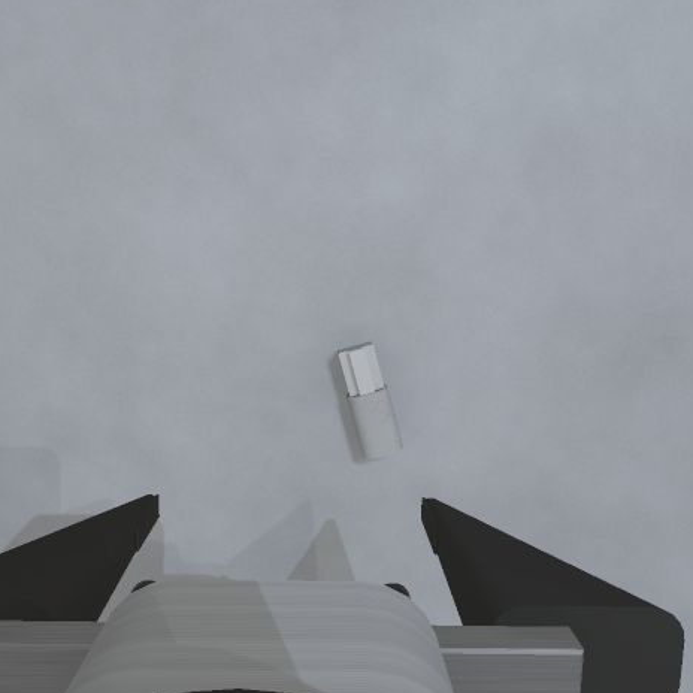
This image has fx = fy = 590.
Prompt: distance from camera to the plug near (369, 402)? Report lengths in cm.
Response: 19.2 centimetres

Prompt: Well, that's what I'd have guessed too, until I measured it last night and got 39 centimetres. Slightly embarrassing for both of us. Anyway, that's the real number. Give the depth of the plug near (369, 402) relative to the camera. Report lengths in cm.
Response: 39 centimetres

